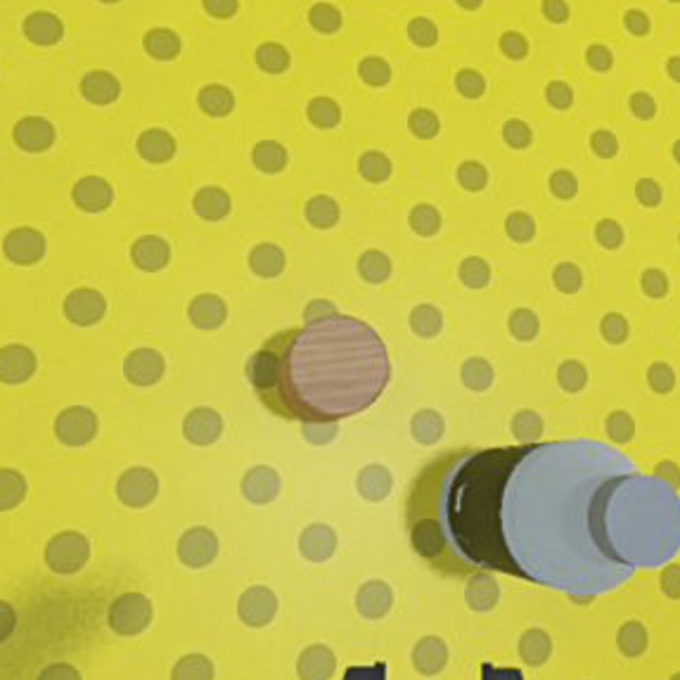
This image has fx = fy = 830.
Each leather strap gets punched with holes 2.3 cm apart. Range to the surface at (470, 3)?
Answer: The depth is 44.8 cm.
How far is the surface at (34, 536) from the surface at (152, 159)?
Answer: roughly 17.6 cm
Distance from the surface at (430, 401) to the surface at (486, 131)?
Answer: Roughly 15 cm.
